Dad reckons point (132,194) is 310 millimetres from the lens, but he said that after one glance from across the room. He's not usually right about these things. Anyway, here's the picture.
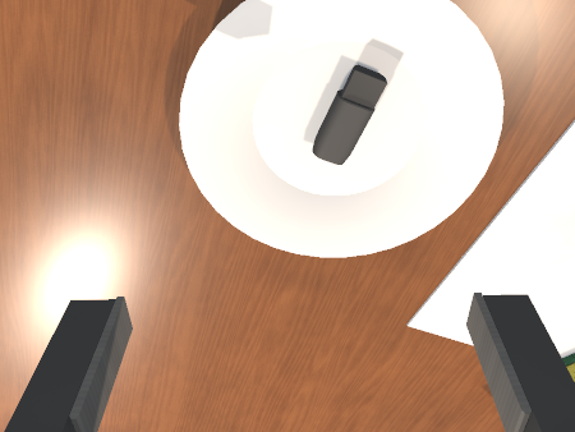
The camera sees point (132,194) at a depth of 287 millimetres.
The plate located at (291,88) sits 243 millimetres from the camera.
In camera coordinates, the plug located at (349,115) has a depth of 236 millimetres.
